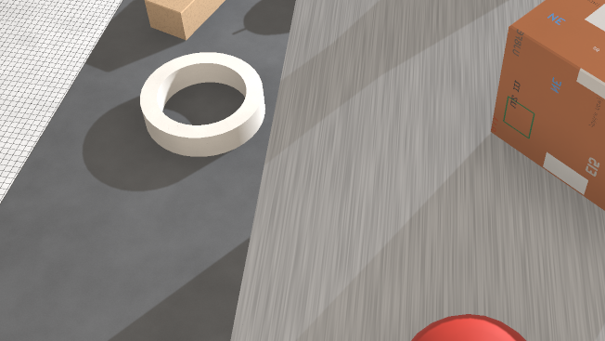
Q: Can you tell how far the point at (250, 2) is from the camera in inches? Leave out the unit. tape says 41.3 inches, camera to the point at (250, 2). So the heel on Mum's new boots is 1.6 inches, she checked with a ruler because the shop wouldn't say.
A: 41.3
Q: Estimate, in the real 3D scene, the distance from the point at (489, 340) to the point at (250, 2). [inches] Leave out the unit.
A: 29.4
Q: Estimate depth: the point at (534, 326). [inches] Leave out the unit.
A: 17.6
